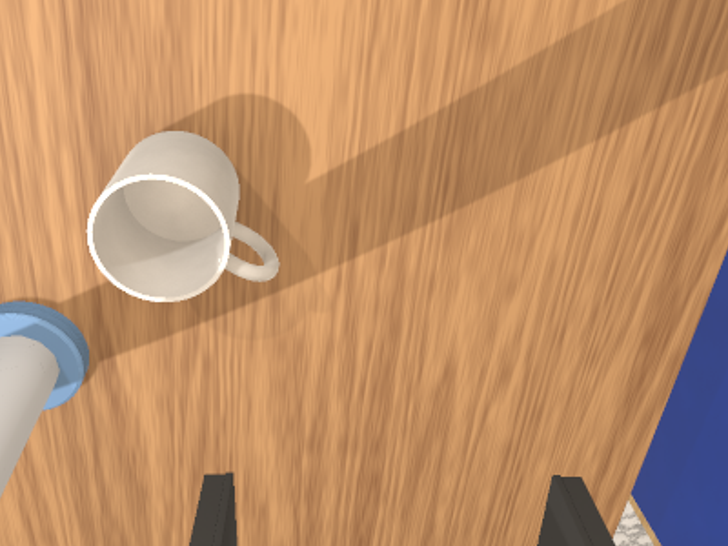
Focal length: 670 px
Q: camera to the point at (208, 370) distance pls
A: 53cm.
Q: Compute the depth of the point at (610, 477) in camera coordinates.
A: 62.6cm.
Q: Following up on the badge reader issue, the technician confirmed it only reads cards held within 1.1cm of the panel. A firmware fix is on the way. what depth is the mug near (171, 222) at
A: 46.5cm.
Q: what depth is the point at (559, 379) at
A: 56.7cm.
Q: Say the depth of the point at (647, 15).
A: 43.7cm.
